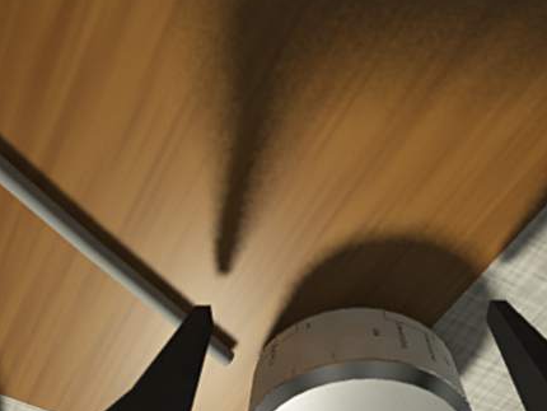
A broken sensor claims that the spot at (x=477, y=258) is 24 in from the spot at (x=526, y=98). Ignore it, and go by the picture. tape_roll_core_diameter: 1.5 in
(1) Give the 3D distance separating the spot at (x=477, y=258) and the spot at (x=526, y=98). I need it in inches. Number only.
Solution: 2.3
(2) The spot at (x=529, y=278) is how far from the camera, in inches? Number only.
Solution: 6.2
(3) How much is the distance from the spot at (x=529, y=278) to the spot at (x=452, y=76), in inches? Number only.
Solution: 3.3
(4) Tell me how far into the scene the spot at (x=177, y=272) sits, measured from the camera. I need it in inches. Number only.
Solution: 6.6
